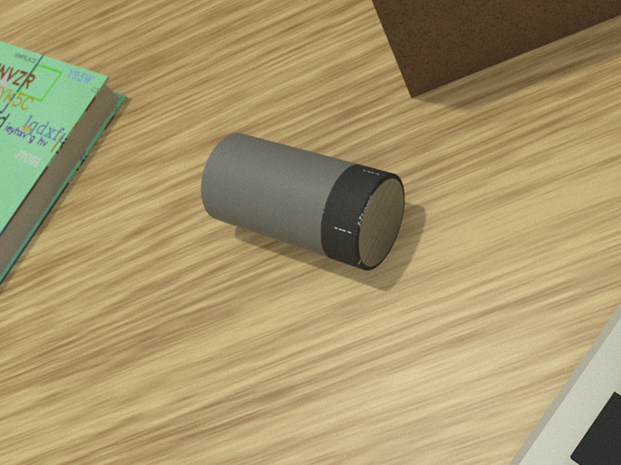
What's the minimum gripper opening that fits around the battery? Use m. approximately 0.025 metres
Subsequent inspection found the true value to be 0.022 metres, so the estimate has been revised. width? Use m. 0.022 metres
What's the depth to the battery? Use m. approximately 0.17 metres
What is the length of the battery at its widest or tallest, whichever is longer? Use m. approximately 0.048 metres
